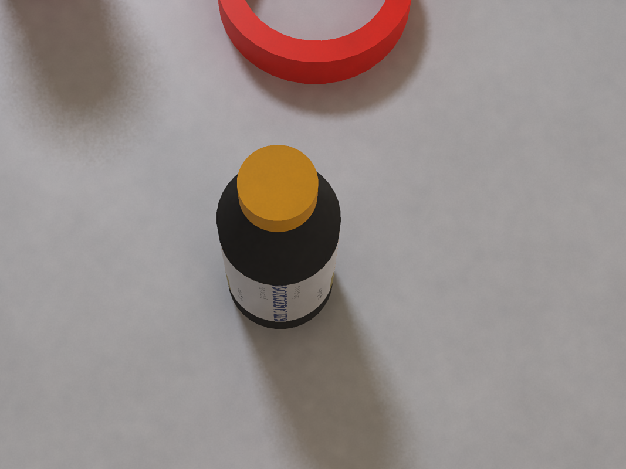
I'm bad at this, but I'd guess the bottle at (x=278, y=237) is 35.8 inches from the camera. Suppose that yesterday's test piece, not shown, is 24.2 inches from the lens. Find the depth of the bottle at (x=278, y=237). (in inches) ~16.7 inches
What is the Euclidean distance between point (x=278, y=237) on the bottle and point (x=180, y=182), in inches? ~5.3 inches
